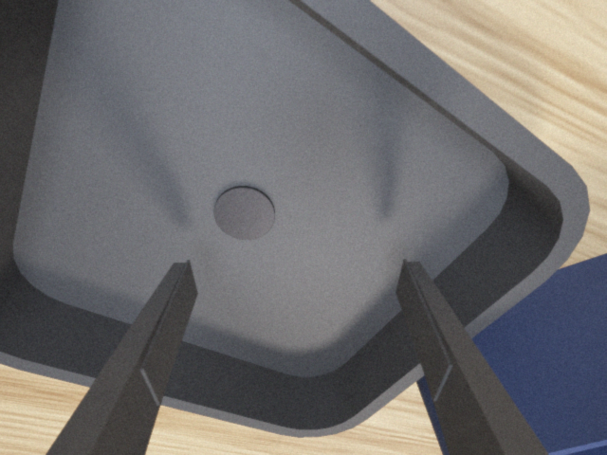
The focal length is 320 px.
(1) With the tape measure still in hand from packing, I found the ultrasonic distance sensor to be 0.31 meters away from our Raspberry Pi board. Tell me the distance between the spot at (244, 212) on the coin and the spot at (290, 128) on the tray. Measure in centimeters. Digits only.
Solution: 3.6
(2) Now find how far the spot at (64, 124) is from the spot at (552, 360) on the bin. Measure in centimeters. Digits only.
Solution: 19.6
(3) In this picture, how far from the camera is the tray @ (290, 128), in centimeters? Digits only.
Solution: 10.9
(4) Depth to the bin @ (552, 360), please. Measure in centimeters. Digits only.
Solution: 12.6
